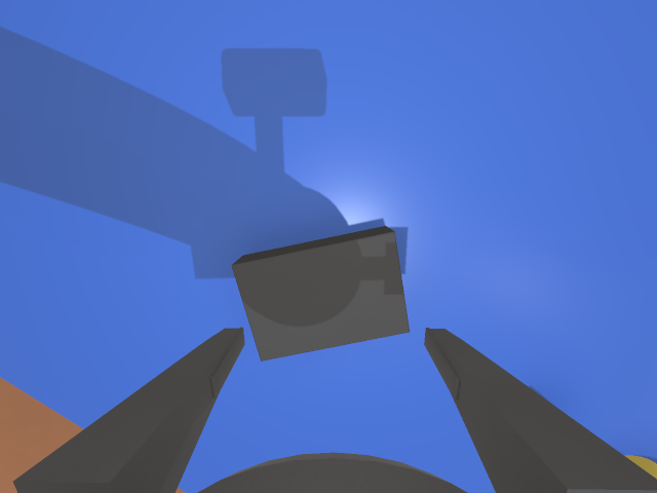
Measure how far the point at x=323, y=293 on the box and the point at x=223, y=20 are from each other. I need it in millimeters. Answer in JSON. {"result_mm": 178}
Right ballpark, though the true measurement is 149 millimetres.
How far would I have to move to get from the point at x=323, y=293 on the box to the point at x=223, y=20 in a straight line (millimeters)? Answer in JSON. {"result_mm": 149}
